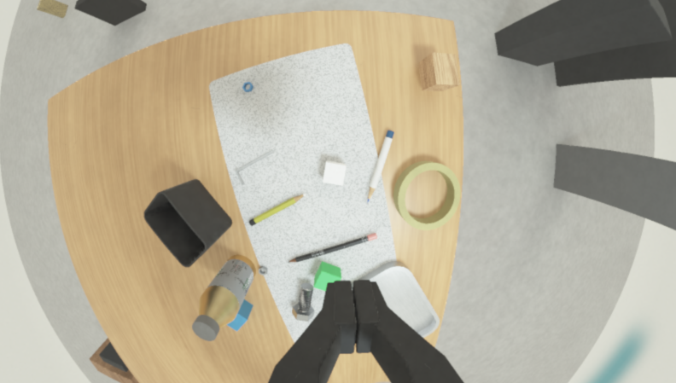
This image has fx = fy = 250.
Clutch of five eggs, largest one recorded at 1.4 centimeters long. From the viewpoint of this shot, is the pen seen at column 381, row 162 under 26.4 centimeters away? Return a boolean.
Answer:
false
